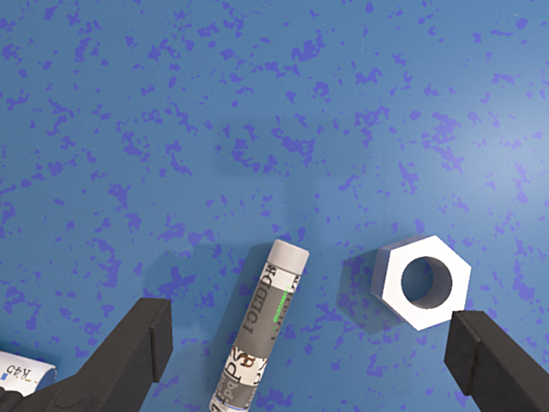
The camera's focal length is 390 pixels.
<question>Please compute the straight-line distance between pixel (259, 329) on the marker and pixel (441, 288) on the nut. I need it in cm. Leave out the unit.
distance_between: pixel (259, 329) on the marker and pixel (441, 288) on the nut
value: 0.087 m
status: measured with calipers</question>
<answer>8.7</answer>
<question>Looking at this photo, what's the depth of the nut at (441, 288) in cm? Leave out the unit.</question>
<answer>18.4</answer>
